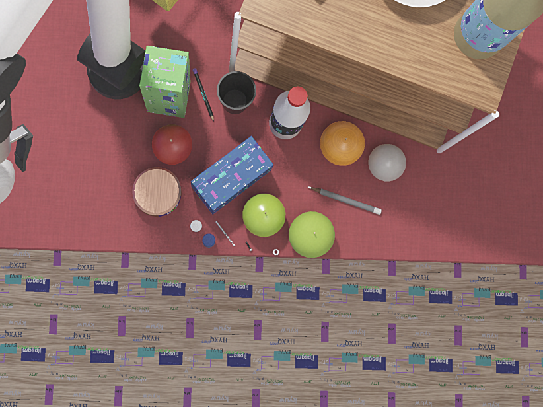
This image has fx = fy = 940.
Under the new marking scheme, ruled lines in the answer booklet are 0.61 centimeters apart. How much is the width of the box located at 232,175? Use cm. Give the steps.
Depth ≈ 161.1 cm
Endpoints: (220, 159), (243, 190)
Span in the image = √((243 - 220)² + (190 - 159)²) = 39 px
True span = depth · span in the image / focal length = 161.1 · 39 / 940 = 6.7 cm
